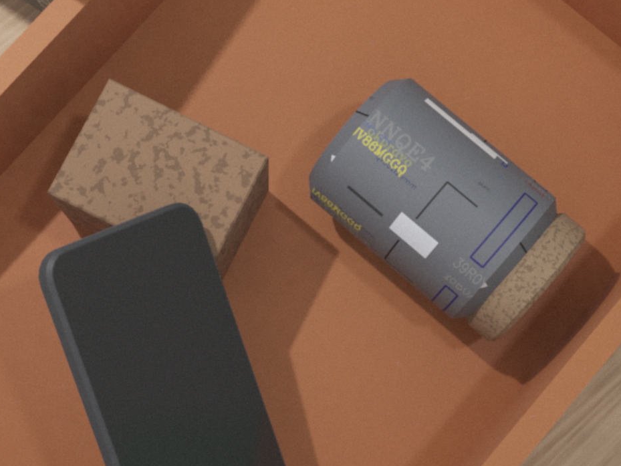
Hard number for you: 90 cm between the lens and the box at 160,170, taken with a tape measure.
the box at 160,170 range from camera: 90 cm
